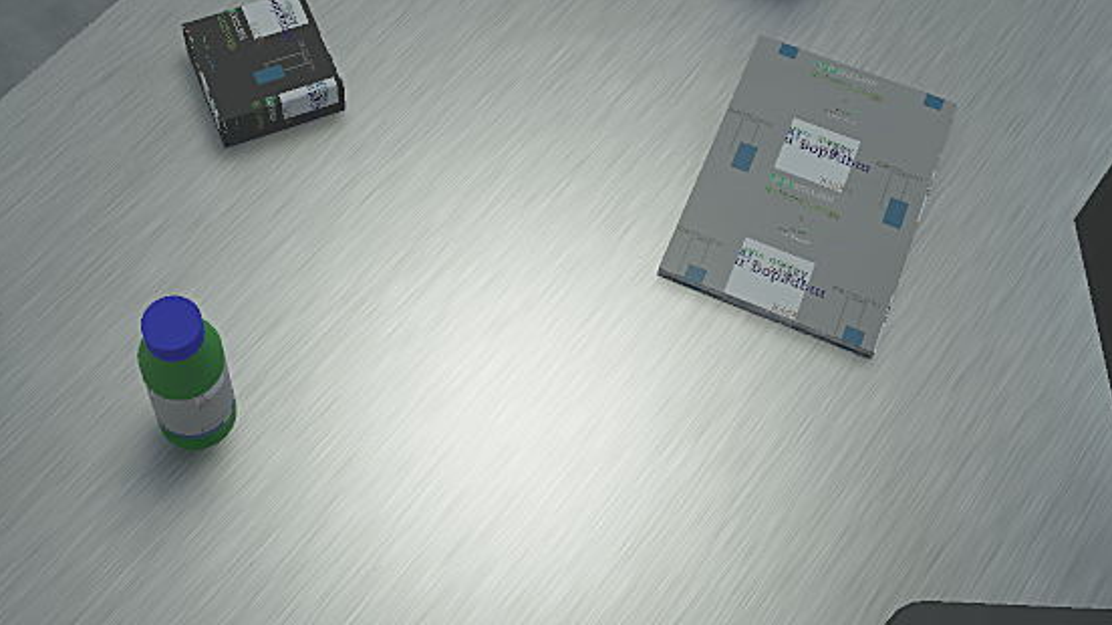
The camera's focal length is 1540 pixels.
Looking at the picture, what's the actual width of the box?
0.079 metres

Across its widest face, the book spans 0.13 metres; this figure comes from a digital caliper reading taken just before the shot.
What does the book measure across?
0.13 metres

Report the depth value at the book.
0.948 metres

